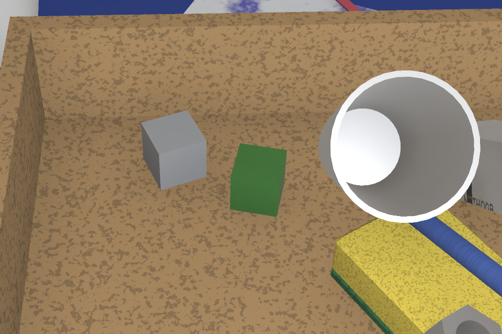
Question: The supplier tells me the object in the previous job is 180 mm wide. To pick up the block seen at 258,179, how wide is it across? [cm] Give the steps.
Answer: Depth ~ 53.7 cm
Edges: (231, 175), (283, 183)
Span in the image = sqrt((283 - 231)**2 + (183 - 175)**2) = 53 px
Focal length ~ 920 px
Physical span = depth * span in the image / focal length = 53.7 * 53 / 920 = 3.1 cm
